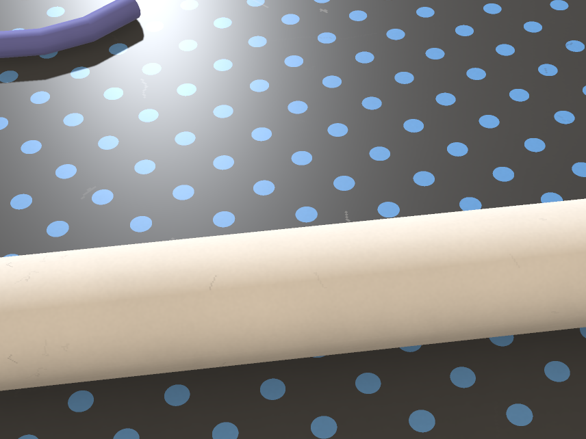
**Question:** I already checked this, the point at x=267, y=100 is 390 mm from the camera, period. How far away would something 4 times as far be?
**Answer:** 1560 mm

